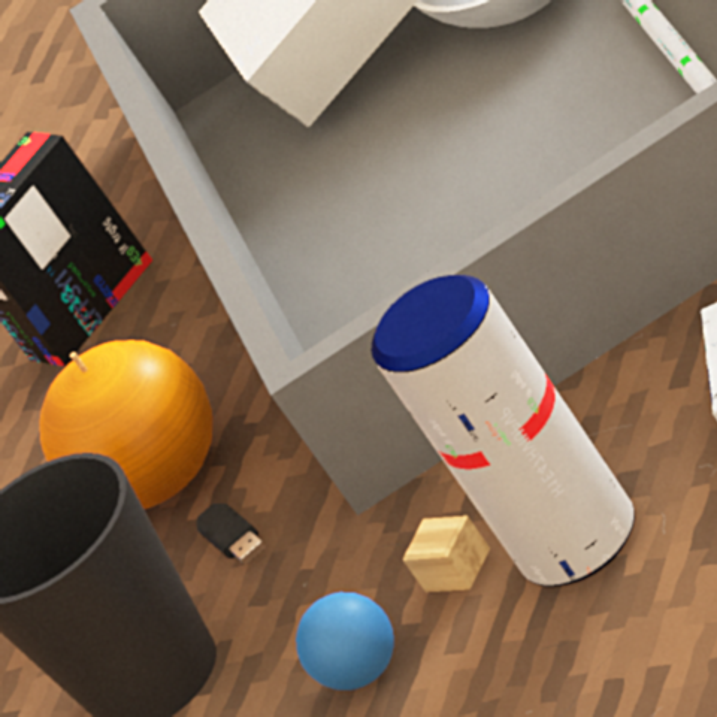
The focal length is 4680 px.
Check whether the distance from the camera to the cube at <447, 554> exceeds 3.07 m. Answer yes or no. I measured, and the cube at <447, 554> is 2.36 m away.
No
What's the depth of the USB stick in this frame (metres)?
2.5 m
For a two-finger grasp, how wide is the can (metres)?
0.06 m
